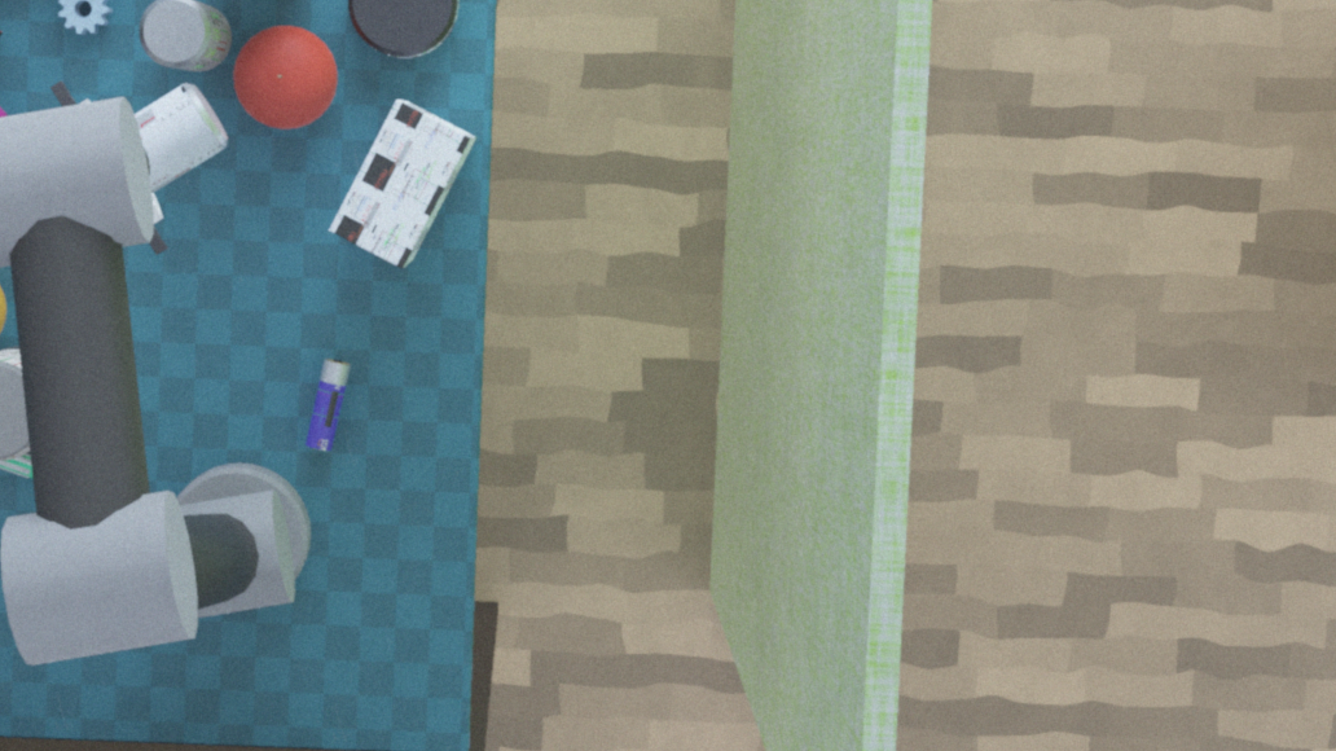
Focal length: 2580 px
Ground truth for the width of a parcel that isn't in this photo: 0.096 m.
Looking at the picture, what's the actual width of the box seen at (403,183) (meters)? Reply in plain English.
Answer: About 0.06 m across.
